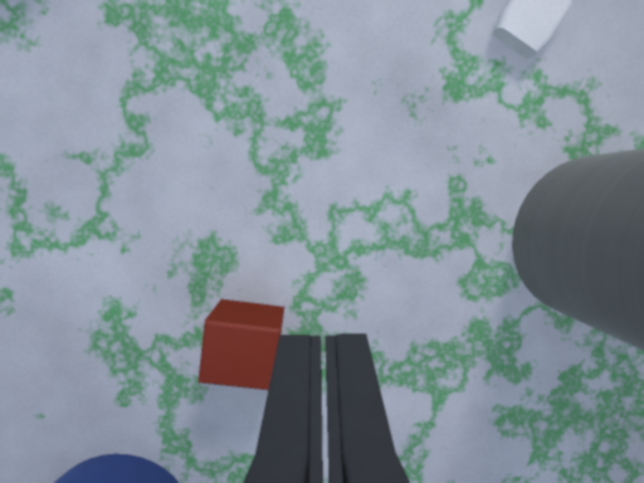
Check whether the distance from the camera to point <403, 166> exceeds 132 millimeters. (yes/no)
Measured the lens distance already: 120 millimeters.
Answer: No.
